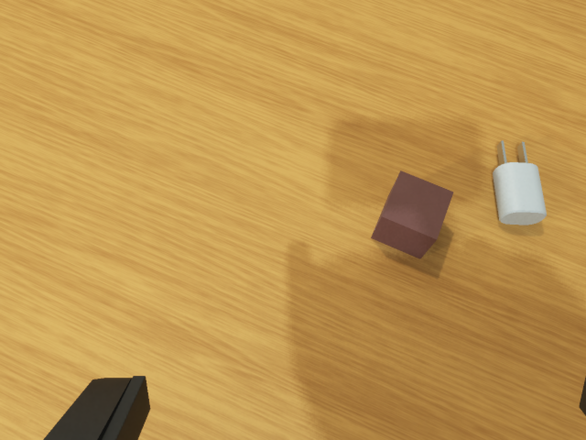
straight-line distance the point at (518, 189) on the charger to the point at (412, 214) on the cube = 70 millimeters
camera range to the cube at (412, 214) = 255 millimeters
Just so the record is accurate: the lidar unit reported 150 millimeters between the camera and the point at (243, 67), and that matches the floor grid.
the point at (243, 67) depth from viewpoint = 150 millimeters
